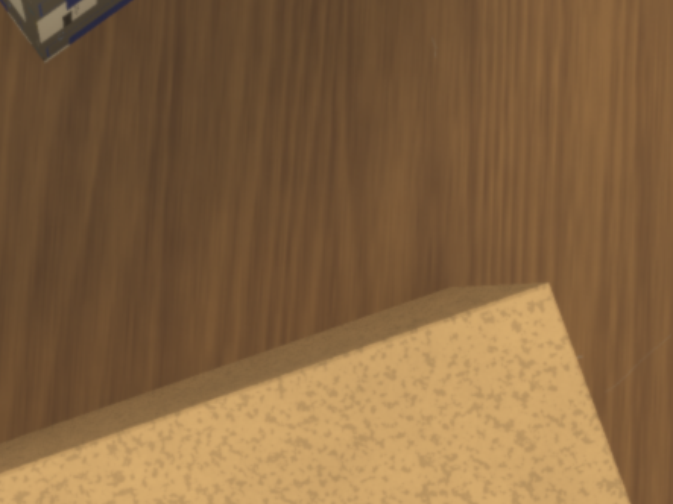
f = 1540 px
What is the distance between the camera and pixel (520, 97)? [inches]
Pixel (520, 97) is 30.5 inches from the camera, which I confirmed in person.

30.5

